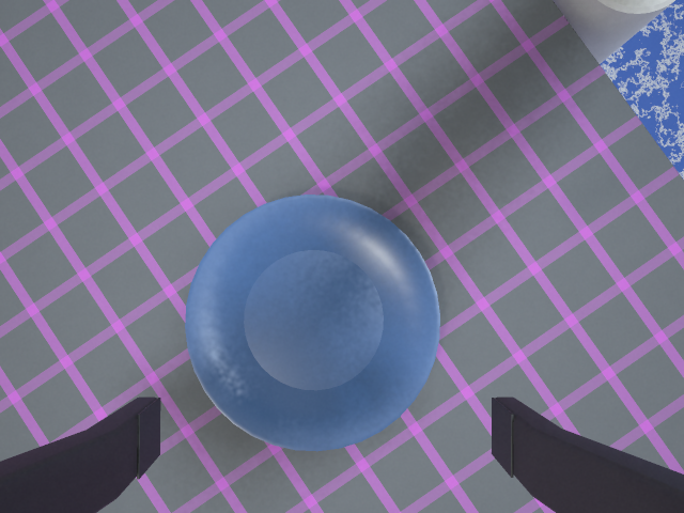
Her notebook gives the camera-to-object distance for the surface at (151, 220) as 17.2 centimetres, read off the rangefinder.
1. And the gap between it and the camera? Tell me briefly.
Relative to the camera, the surface at (151, 220) sits at a depth of 17.2 centimetres.
